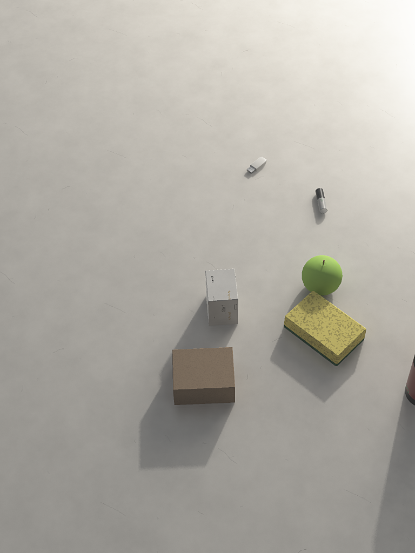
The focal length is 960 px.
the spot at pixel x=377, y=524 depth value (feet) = 4.6
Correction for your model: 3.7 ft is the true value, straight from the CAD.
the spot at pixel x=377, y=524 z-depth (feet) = 3.7
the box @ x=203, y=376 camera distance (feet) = 4
